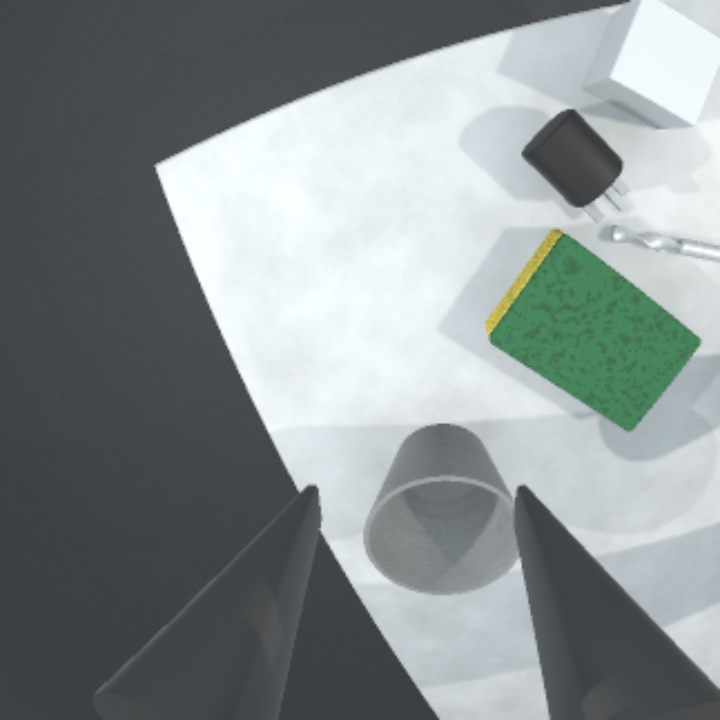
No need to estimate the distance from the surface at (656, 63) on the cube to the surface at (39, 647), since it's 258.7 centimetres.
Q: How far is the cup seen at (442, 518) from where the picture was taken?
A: 37.1 centimetres
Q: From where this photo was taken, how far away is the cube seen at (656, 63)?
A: 21.1 centimetres
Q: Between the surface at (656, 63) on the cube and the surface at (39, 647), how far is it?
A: 258.7 centimetres
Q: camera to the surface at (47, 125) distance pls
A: 95.4 centimetres
